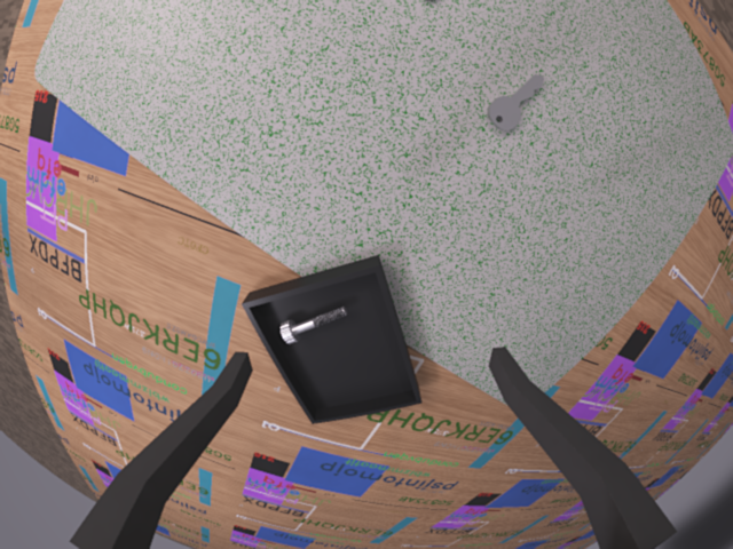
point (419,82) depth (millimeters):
147
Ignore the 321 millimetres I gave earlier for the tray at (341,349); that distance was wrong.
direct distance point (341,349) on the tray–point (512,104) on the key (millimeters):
186
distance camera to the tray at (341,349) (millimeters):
214
